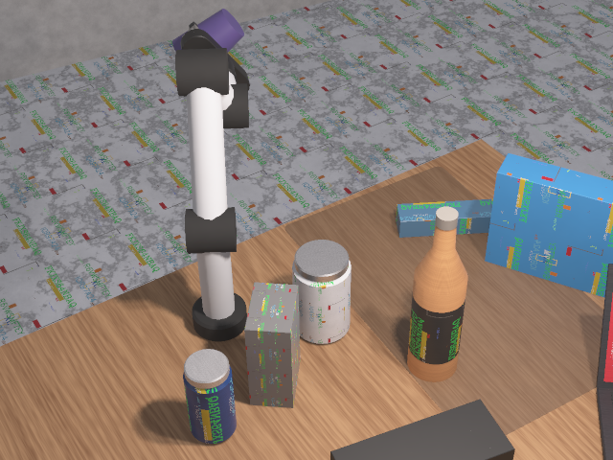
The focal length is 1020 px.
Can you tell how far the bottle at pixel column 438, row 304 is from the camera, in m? About 1.43 m.
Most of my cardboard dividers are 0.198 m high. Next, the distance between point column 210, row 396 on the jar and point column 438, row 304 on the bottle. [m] ~0.34 m
